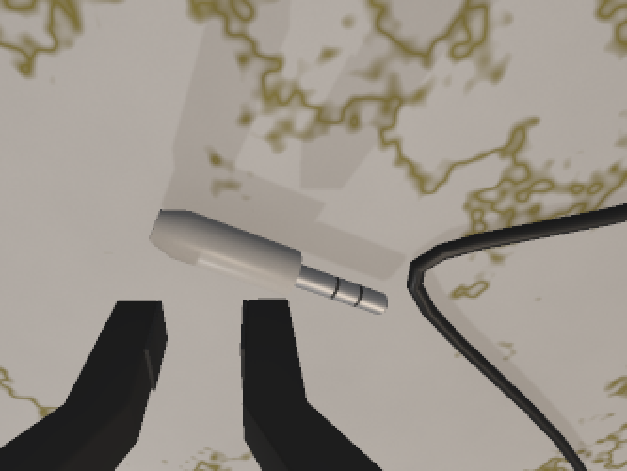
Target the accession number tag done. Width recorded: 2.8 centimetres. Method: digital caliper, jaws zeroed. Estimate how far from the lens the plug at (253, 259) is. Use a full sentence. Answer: The camera sees the plug at (253, 259) at a depth of 11.1 centimetres.
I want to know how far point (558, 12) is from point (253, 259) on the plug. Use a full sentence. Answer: From point (253, 259) on the plug to point (558, 12) it is 8.8 centimetres.
